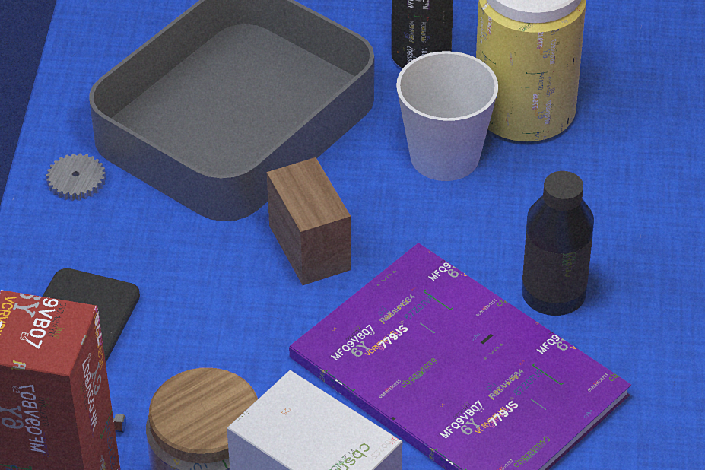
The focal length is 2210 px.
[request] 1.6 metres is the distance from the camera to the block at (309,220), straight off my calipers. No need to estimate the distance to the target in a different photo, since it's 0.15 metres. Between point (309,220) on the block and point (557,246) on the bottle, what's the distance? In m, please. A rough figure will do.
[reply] Point (309,220) on the block and point (557,246) on the bottle are 0.2 metres apart.
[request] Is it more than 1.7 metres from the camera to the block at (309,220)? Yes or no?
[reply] No
